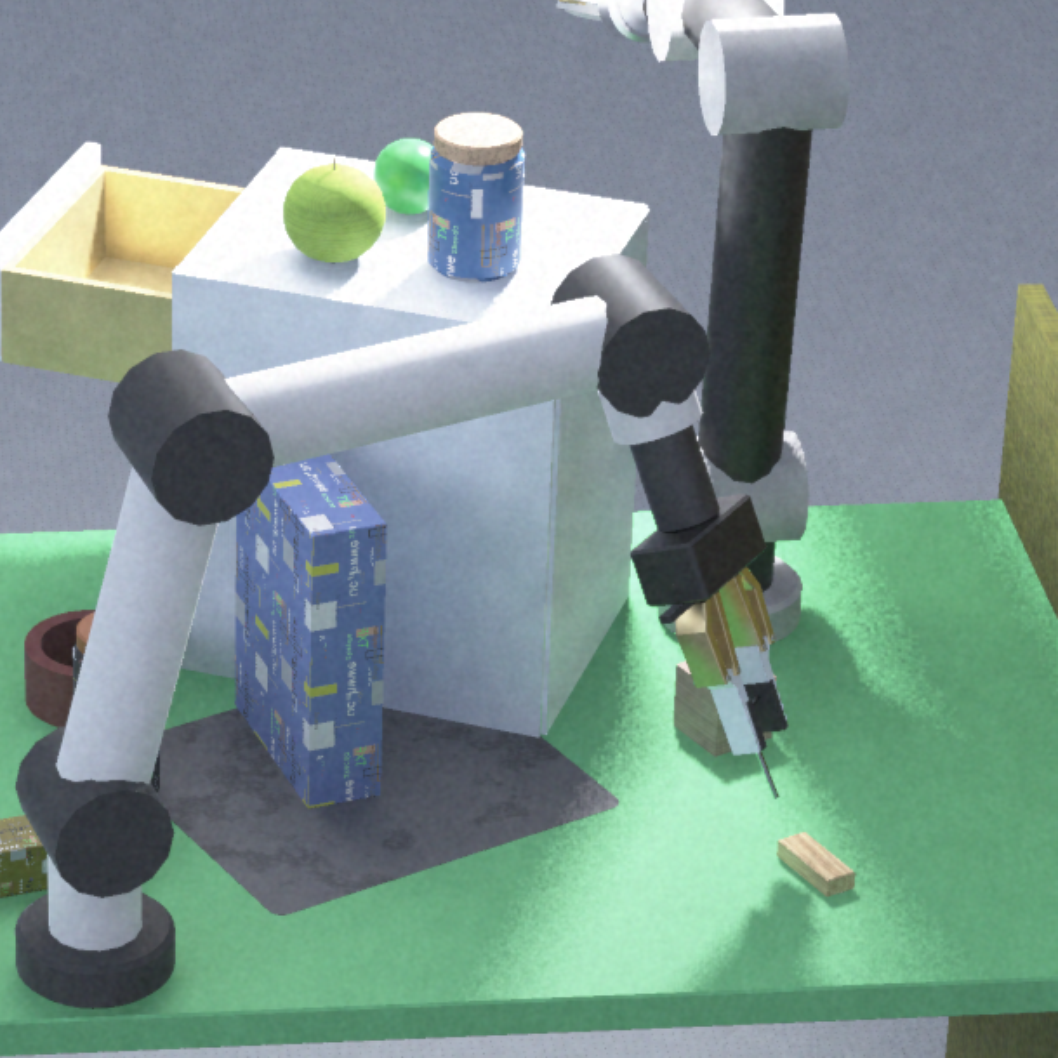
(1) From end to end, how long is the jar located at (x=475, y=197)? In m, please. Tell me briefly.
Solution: 0.12 m or so.
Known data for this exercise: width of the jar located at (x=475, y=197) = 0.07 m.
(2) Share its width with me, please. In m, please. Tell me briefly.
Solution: 0.07 m, going by the figure you gave.
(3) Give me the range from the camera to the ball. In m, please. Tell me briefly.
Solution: 3.71 m.
